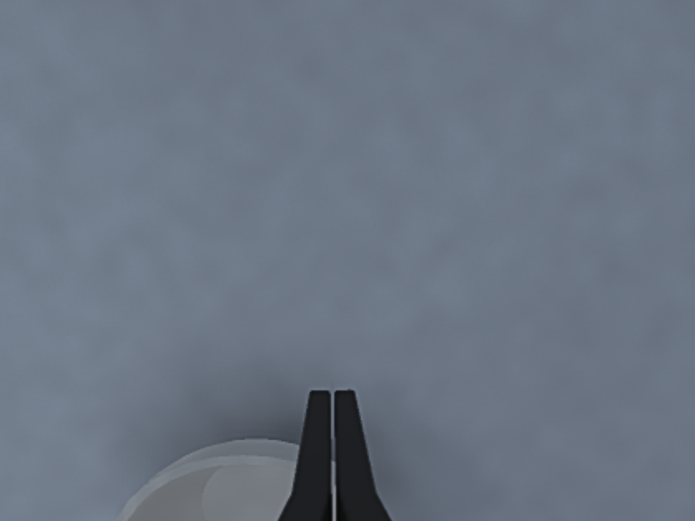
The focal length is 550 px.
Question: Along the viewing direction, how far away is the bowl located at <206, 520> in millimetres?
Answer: The camera is separated from the bowl located at <206, 520> by 187 mm.

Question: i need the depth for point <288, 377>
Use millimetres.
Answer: The camera is separated from point <288, 377> by 172 mm.

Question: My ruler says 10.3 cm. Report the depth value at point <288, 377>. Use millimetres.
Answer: Relative to the camera, point <288, 377> sits at a depth of 103 mm.

